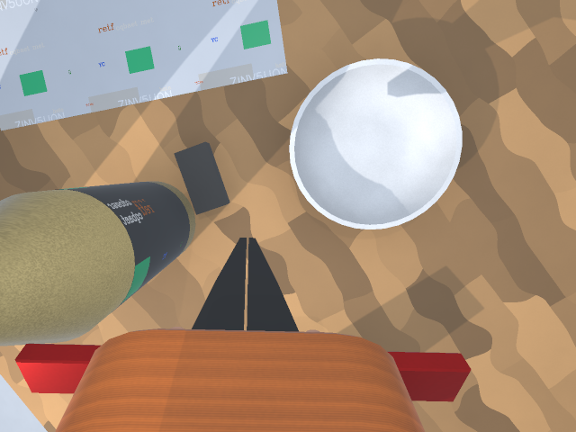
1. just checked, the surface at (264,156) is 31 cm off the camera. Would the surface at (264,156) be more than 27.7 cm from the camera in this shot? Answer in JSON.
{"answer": true}
